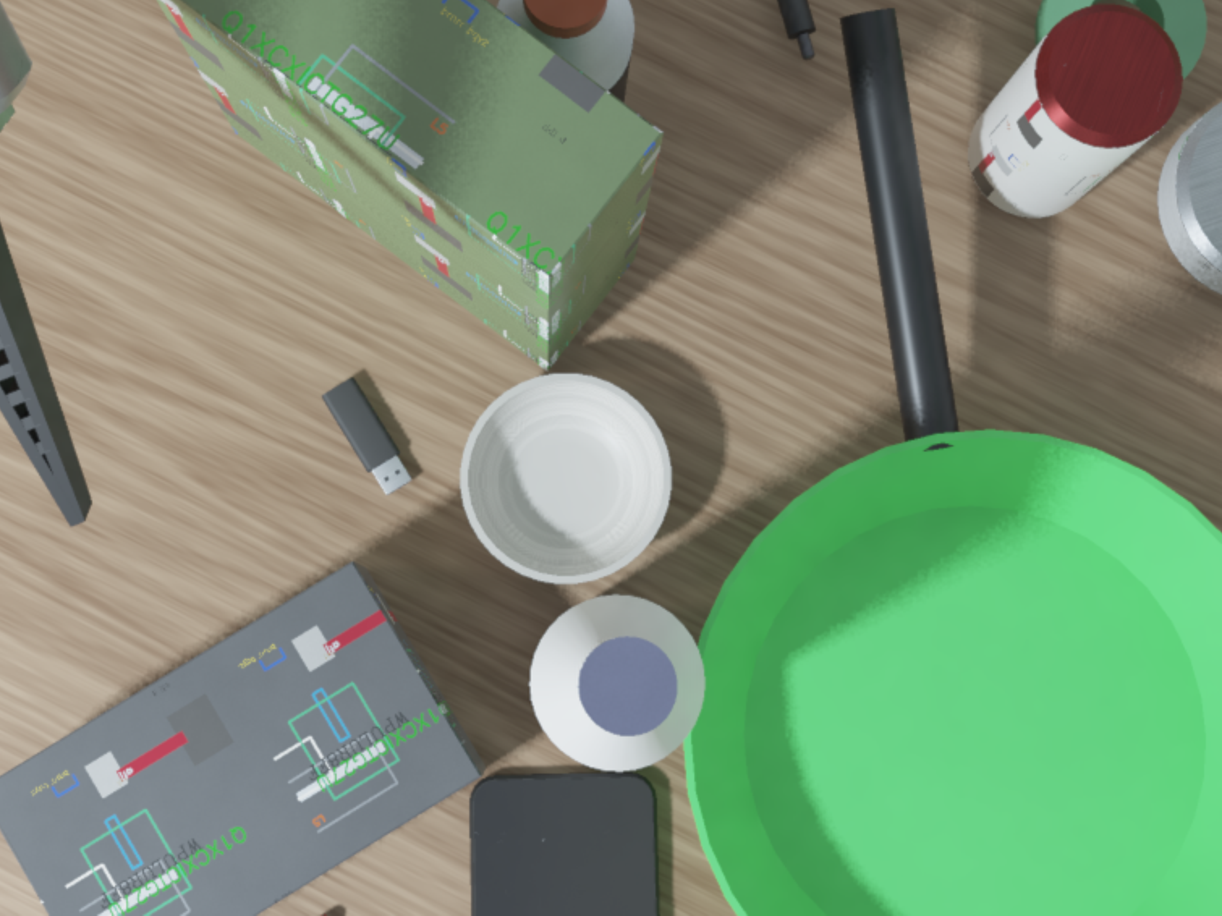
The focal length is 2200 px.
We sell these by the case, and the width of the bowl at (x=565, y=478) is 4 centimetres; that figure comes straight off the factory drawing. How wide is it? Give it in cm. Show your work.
Real size ≈ 4.0 cm (given)
So the width is 4.0 cm.
